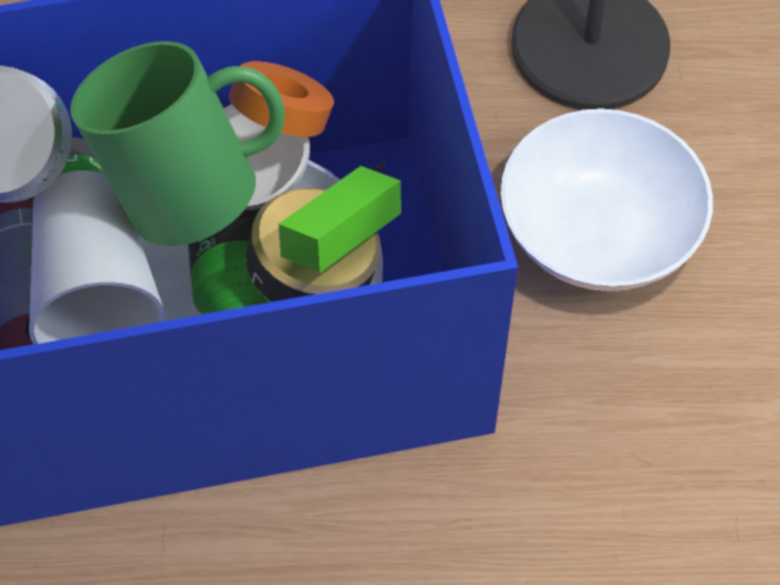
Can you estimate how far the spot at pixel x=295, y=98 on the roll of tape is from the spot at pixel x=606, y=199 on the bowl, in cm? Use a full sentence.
The 3D distance between the spot at pixel x=606, y=199 on the bowl and the spot at pixel x=295, y=98 on the roll of tape comes to 28.1 cm.

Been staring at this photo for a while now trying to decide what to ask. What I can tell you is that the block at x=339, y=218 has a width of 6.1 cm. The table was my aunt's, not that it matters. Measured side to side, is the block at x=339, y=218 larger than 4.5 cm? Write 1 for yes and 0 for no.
1

